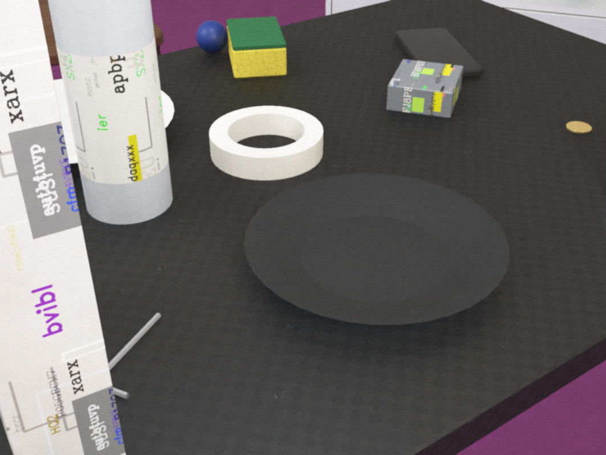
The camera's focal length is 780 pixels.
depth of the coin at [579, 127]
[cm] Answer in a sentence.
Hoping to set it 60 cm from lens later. The coin at [579, 127] has a depth from the camera of 81 cm.
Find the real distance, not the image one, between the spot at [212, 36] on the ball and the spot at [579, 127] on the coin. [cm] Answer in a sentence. The Euclidean distance from the spot at [212, 36] on the ball to the spot at [579, 127] on the coin measures 45 cm.
